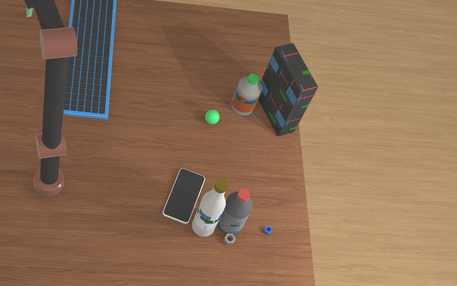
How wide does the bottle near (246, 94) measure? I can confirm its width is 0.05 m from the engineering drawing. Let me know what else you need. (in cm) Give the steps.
True size ≈ 5.0 cm (as stated)
So the width is 5.0 cm.
